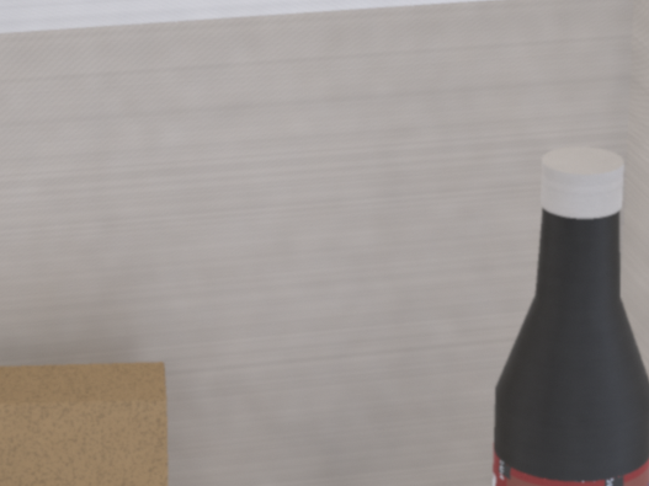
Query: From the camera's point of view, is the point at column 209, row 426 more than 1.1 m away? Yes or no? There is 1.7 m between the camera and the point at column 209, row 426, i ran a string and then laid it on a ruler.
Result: yes
